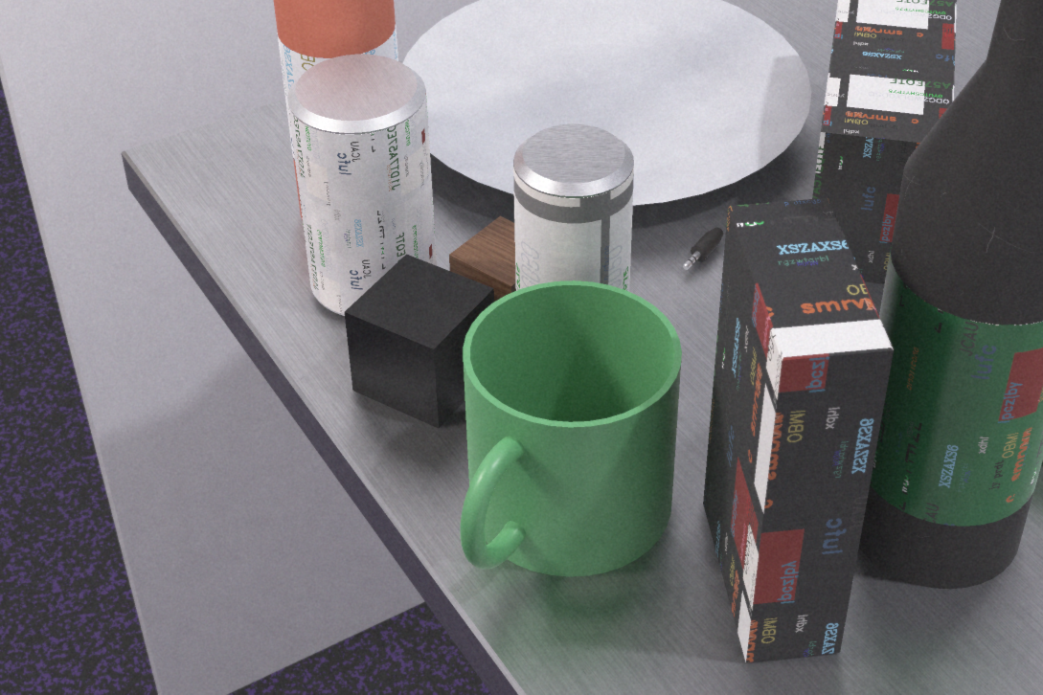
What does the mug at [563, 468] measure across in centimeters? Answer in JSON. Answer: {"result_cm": 8.8}
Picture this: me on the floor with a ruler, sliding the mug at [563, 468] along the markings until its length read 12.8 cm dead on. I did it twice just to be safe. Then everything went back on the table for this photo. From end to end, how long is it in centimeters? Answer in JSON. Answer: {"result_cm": 12.8}
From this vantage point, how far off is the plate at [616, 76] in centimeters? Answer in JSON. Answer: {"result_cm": 101.6}
